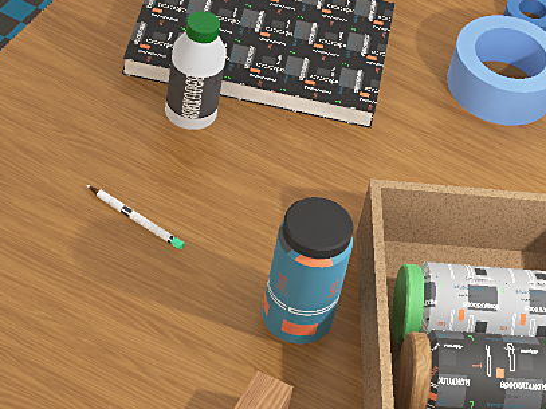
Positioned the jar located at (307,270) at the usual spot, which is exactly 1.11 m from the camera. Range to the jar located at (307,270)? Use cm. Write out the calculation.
Depth = 111.0 cm, as given
So the depth is 111.0 cm.
